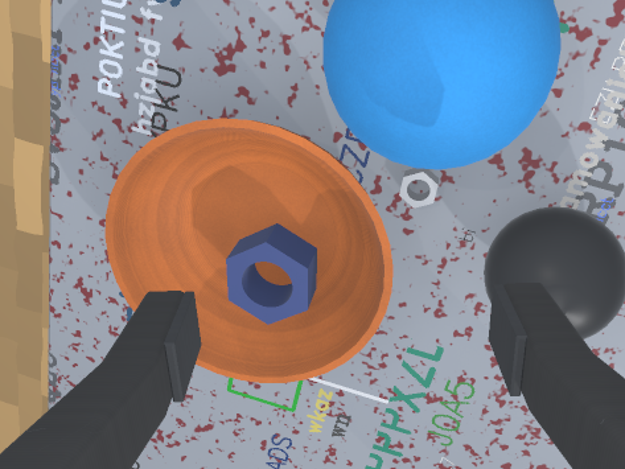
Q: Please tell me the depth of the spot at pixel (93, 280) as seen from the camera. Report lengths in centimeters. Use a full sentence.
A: In camera coordinates, the spot at pixel (93, 280) has a depth of 29.6 cm.
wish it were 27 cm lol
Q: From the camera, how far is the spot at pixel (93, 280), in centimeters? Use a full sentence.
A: The distance from the camera to the spot at pixel (93, 280) is 29.6 cm.
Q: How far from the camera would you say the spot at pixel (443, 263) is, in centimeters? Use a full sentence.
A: The z-distance from the camera to the spot at pixel (443, 263) is 25.4 cm.
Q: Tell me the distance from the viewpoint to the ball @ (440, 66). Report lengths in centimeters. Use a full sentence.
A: The distance from the camera to the ball @ (440, 66) is 15.7 cm.
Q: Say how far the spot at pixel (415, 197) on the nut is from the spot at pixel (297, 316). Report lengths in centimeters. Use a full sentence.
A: In the real scene, the spot at pixel (415, 197) on the nut and the spot at pixel (297, 316) are separated by 7.1 cm, point to point.
